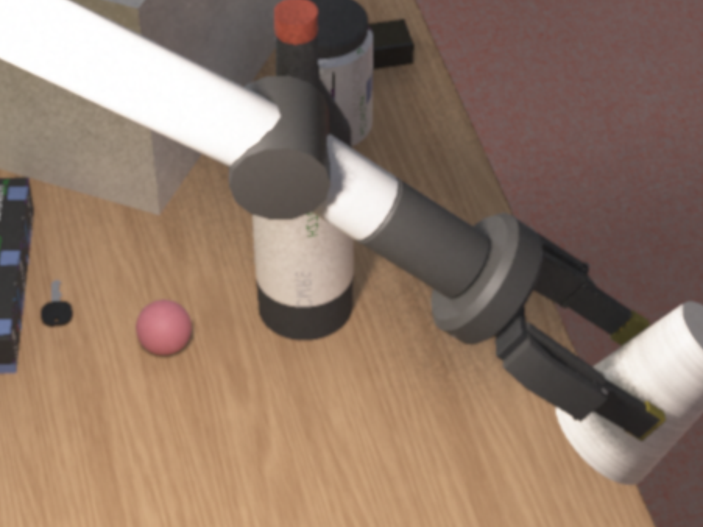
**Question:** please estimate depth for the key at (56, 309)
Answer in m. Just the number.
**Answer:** 1.58

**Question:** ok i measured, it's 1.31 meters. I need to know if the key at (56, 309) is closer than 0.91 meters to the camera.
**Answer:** nope

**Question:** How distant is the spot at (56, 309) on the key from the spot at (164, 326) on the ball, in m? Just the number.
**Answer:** 0.09

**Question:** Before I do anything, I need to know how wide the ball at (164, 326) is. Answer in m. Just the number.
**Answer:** 0.03

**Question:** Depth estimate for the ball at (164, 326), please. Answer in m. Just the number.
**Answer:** 1.27

